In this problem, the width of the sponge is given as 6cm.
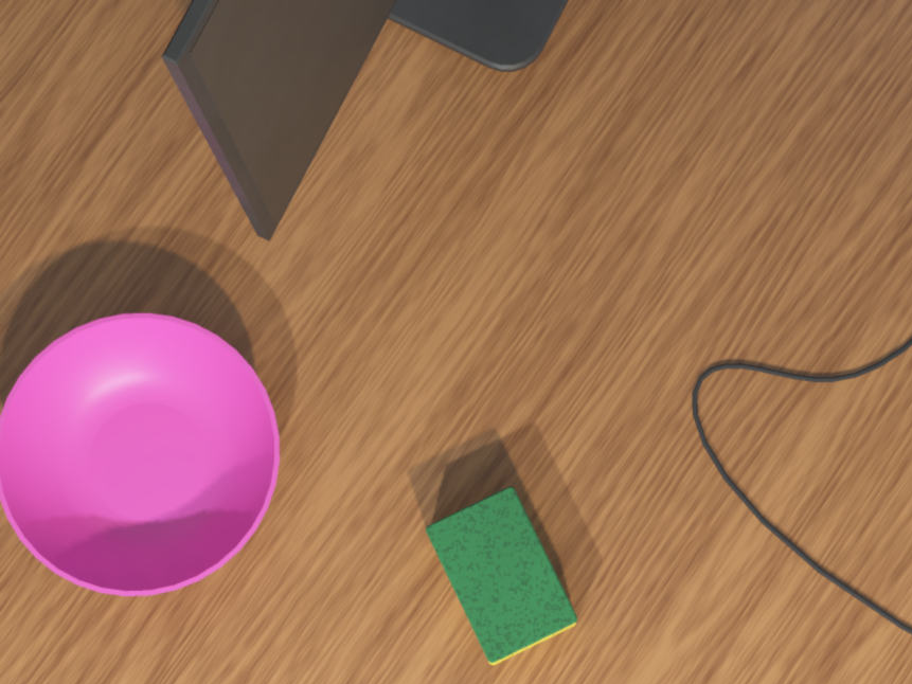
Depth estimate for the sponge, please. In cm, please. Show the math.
Physical size ~ 6.0 cm (from the question)
Opposite edges: (458, 596), (545, 554)
Size in pixels = sqrt((545 - 458)**2 + (596 - 554)**2) = 97 px
Focal length ~ 2260 px
Distance from the camera = focal length * physical size / size in pixels = 2260 * 6.0 / 97 = 139.8 cm
